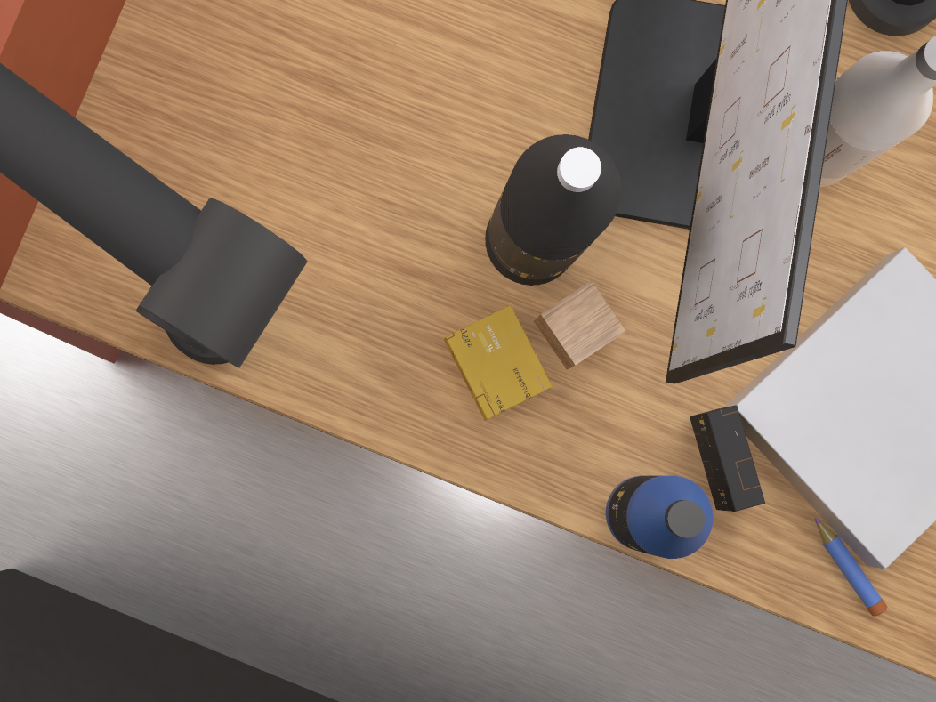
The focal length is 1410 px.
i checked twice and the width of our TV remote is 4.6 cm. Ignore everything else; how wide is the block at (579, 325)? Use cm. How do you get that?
Depth: about 127.7 cm
Opposite edges: (549, 345), (608, 306)
Size in pixels = sqrt((608 - 549)^2 + (345 - 306)^2) = 71 px
Physical size = depth * size in pixels / focal length = 127.7 * 71 / 1410 = 6.4 cm
